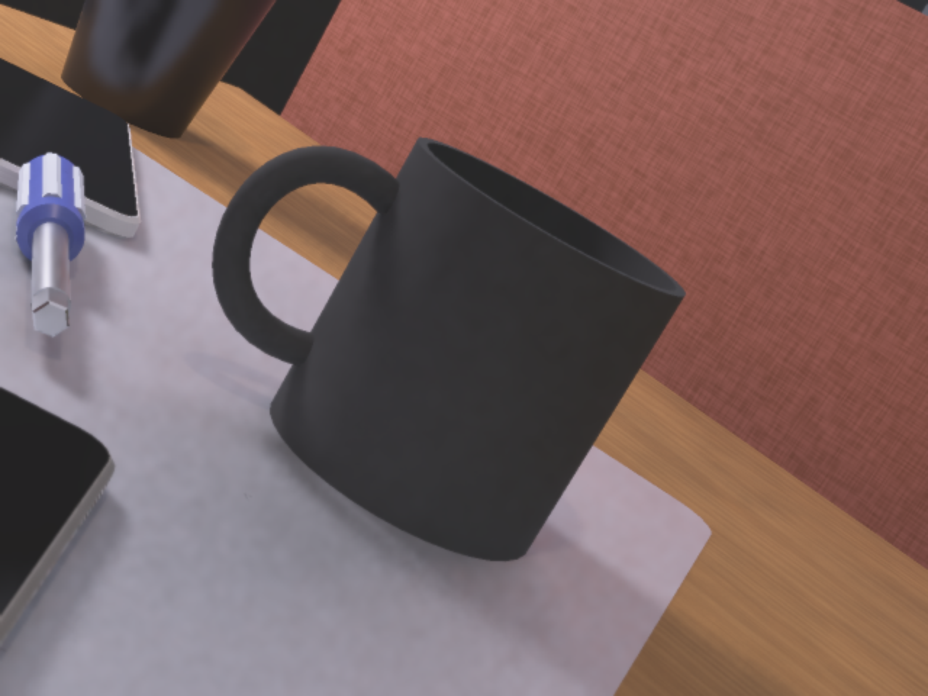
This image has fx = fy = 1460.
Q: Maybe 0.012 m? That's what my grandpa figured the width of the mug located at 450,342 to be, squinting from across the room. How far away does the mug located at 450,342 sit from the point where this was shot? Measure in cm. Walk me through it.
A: Actual span ~ 11.5 cm
Edges: (226, 209), (596, 438)
Span in pixels = sqrt((596 - 226)**2 + (438 - 209)**2) = 435 px
Depth = focal length * actual span / span in pixels = 1460 * 11.5 / 435 = 38.6 cm
